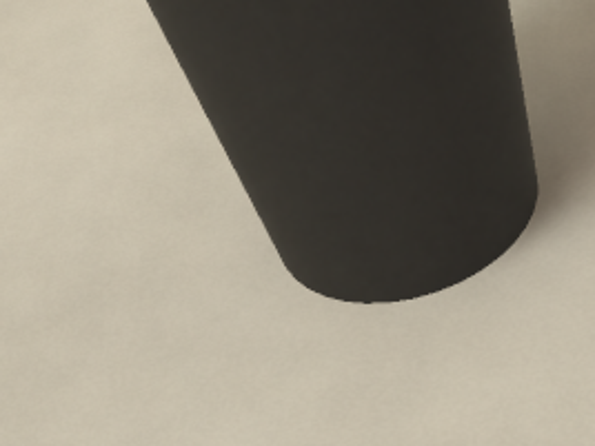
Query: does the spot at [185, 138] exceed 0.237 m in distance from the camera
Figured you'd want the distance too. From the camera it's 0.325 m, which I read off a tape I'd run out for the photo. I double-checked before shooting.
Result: Yes
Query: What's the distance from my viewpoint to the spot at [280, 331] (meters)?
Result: 0.285
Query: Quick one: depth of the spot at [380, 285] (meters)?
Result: 0.28
